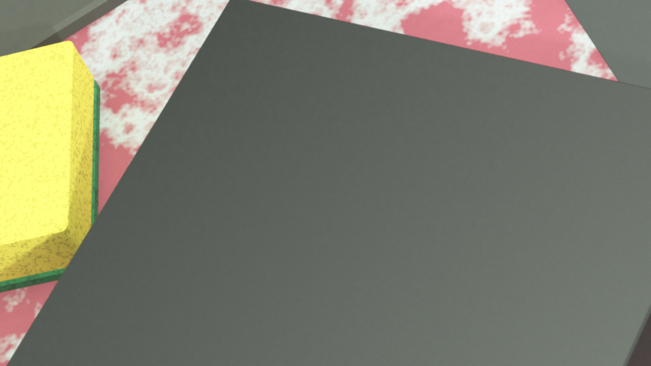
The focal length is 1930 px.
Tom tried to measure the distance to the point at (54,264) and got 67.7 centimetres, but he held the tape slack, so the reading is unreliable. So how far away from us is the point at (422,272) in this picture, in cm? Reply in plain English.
Relative to the camera, the point at (422,272) sits at a depth of 63.8 centimetres.
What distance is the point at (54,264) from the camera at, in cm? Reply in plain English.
Seen from the camera, the point at (54,264) lies at a depth of 73 centimetres.
